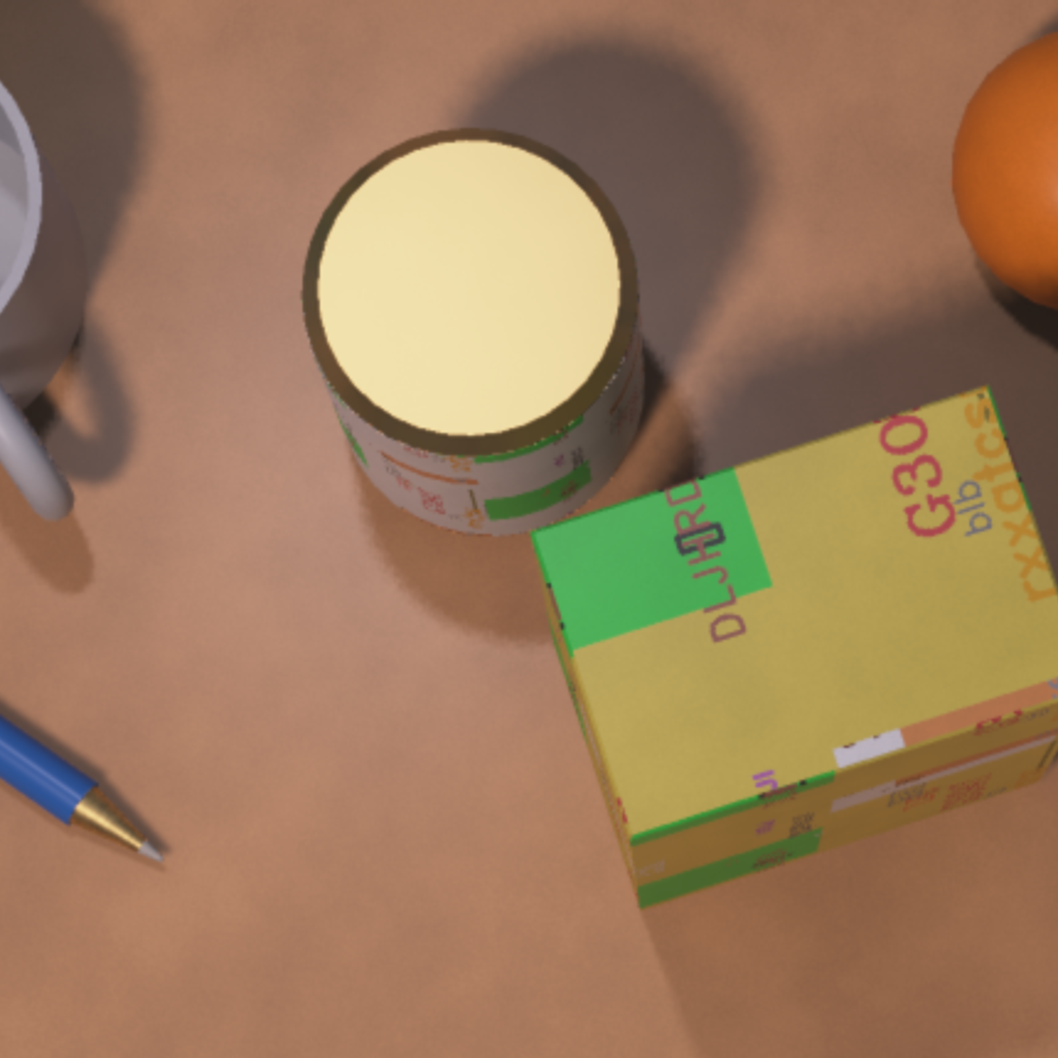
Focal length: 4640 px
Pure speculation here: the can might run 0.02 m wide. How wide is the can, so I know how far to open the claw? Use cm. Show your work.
Depth ≈ 101.7 cm
Opposite edges: (310, 343), (639, 321)
Apparent span = √((639 - 310)² + (343 - 321)²) = 330 px
Real span = depth × apparent span / focal length = 101.7 × 330 / 4640 = 7.2 cm
